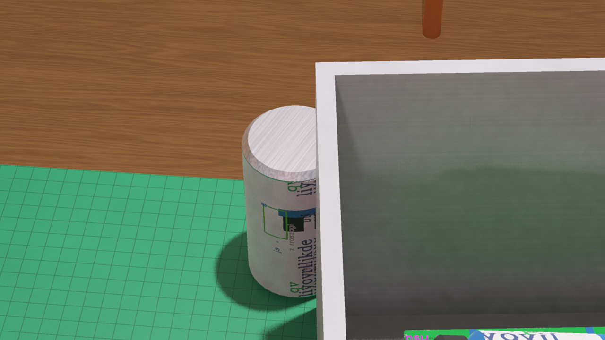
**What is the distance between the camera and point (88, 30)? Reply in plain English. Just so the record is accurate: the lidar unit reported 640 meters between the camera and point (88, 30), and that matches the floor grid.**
That 640 meters doesn't fit this picture. I'd estimate 2.182 meters.

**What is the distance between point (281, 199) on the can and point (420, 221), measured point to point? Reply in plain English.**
Close to 0.086 meters.

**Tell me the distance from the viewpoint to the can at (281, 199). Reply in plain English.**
About 0.871 meters.

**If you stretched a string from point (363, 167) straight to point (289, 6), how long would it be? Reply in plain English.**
Roughly 1.414 meters in a straight line.

